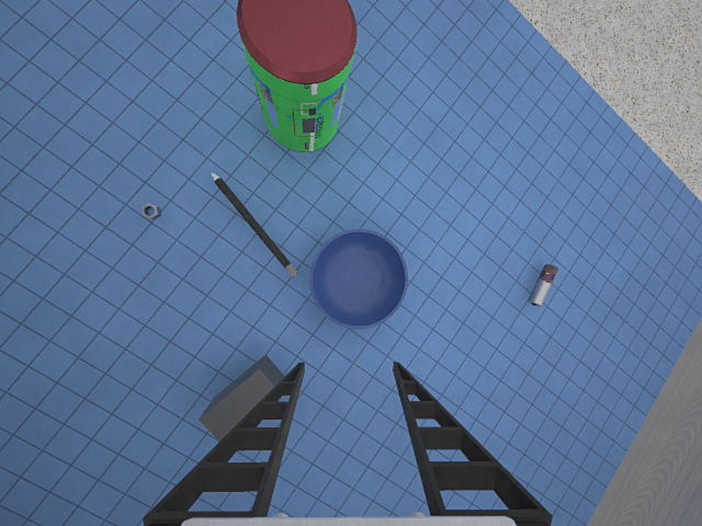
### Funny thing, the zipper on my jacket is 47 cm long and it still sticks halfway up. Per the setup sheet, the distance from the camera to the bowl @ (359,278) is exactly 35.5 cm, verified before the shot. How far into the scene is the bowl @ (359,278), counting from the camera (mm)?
355 millimetres.

